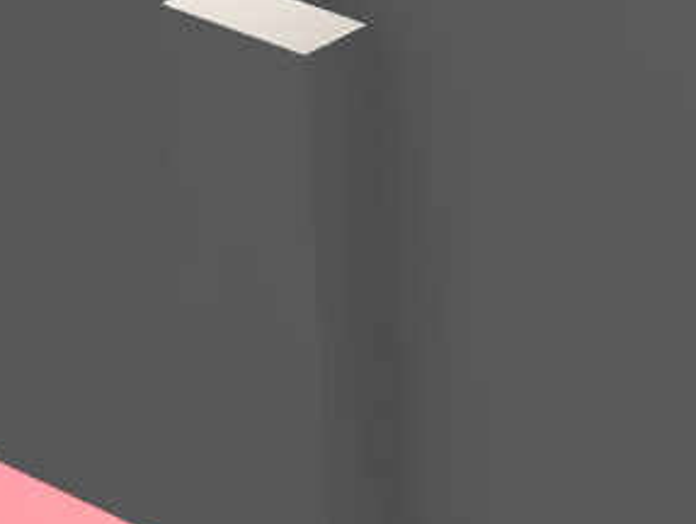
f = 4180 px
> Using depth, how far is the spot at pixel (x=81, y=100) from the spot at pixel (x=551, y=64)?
7.8 in.
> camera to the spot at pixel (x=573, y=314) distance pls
44.7 in.
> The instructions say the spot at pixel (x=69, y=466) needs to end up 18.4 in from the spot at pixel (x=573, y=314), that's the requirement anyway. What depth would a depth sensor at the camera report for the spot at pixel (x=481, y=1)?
43.9 in.
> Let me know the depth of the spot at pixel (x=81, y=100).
49.3 in.
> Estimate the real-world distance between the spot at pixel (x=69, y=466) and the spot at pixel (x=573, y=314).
9.7 in.
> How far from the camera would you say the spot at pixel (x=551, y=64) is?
43.6 in.
